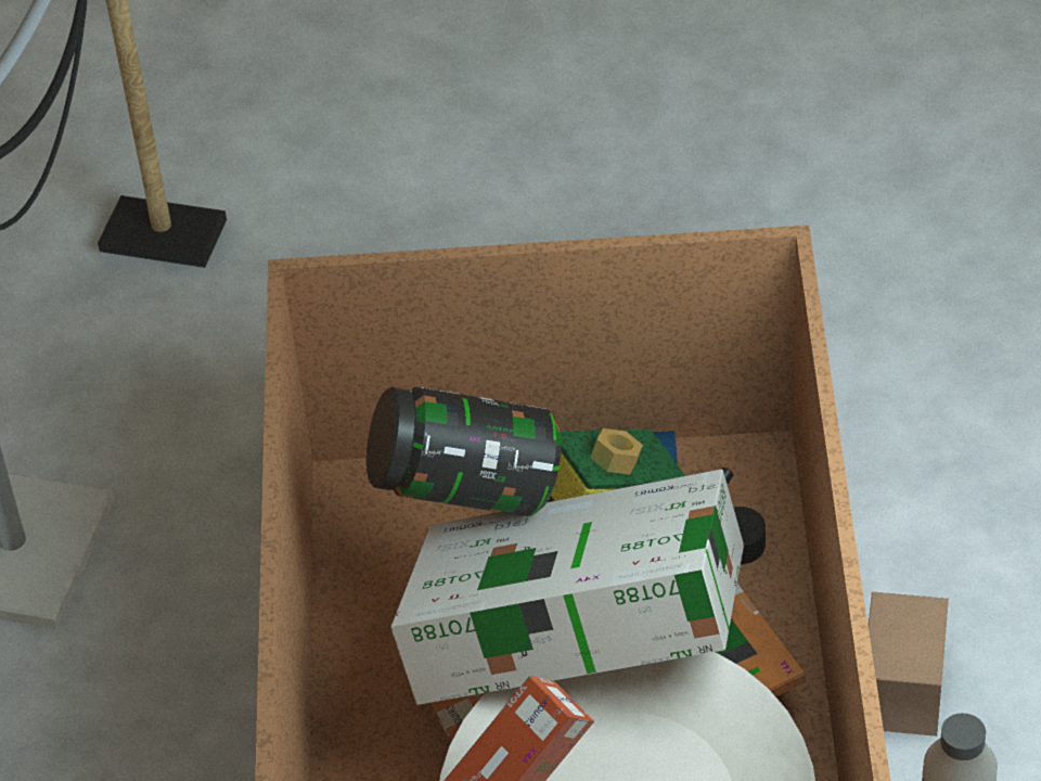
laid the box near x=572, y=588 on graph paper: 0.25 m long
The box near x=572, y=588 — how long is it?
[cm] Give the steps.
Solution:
Actual size ≈ 25.0 cm (as stated)
So the length is 25.0 cm.
